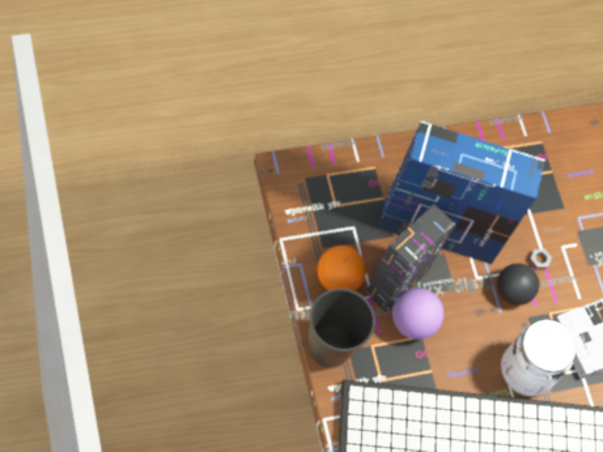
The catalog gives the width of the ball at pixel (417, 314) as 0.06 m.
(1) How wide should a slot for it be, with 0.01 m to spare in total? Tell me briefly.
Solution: That comes to 0.07 m.
